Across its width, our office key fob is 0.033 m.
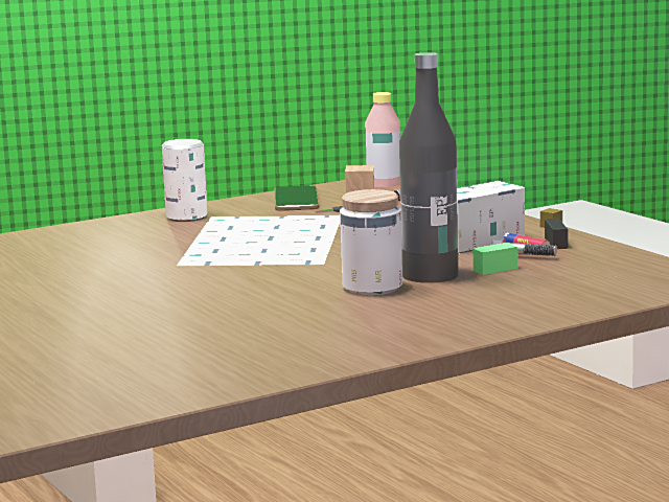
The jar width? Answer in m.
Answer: 0.08 m
